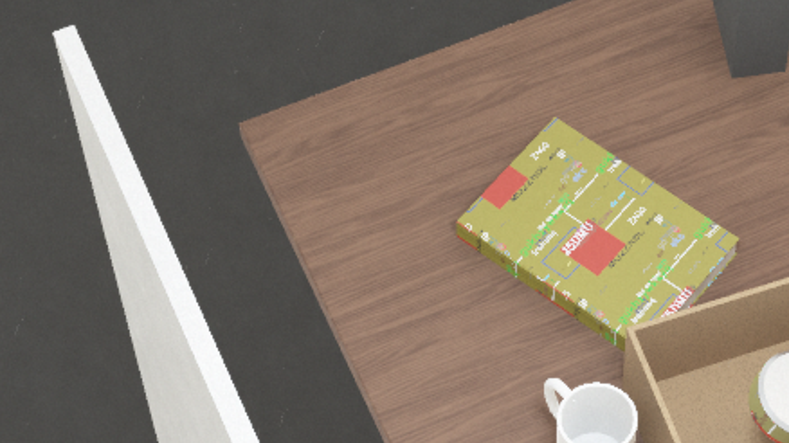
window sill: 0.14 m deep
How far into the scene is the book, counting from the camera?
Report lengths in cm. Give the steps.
True span ≈ 22.9 cm
Edges: (503, 172), (693, 303)
Span in pixels = √((693 - 503)² + (303 - 172)²) = 231 px
Focal length ≈ 2690 px
Distance = focal length · true span / span in pixels = 2690 · 22.9 / 231 = 266.7 cm
